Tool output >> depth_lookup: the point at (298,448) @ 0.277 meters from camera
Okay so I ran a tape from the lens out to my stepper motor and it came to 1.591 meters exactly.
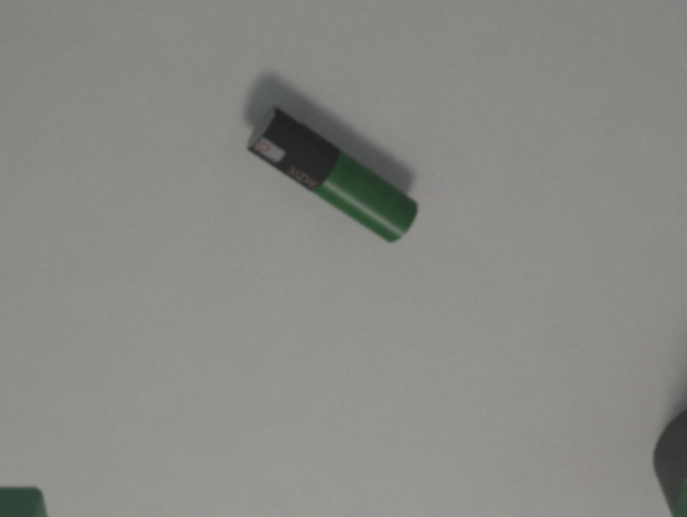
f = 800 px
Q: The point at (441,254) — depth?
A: 0.242 meters from the camera.
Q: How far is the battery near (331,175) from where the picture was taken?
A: 0.21 meters from the camera.
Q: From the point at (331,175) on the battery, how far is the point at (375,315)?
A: 0.058 meters
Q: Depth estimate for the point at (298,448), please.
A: From what you told me, 0.277 meters.
